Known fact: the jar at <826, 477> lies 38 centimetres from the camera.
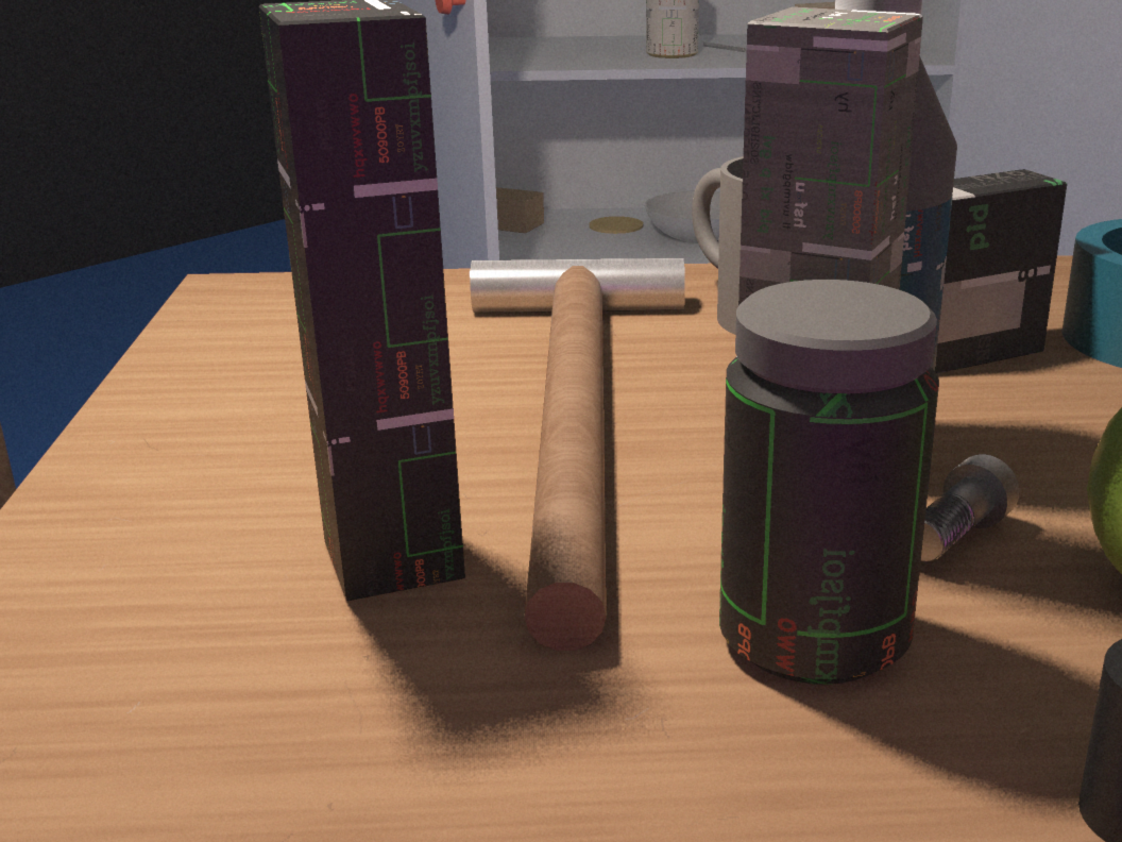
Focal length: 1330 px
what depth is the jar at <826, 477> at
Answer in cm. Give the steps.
Distance ≈ 38.0 cm (as stated)
No estimate is needed, so the answer is 38.0 cm.
